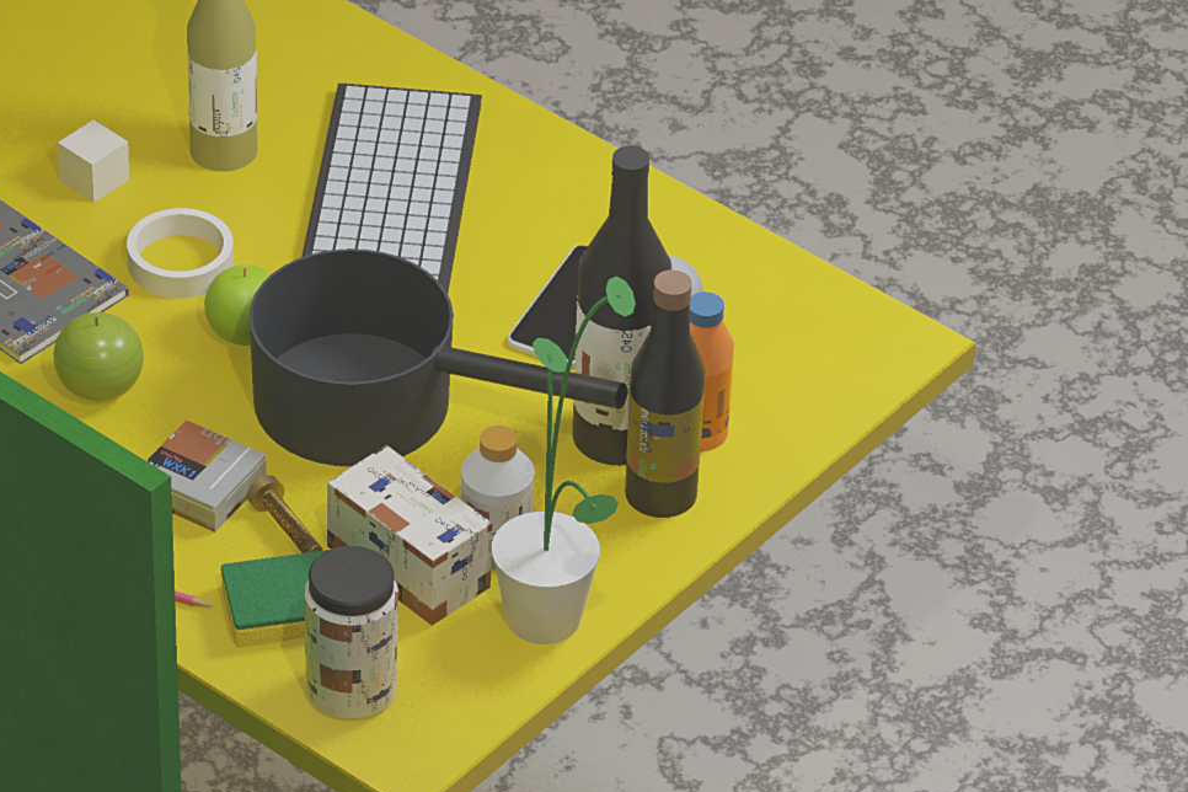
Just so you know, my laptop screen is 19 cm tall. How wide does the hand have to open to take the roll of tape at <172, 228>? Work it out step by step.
Distance from the camera ≈ 445.2 cm
Opposite edges: (129, 256), (233, 250)
Size in pixels = sqrt((233 - 129)^2 + (256 - 250)^2) = 104 px
Focal length ≈ 5170 px
Real size = distance from the camera * size in pixels / focal length = 445.2 * 104 / 5170 = 9.0 cm
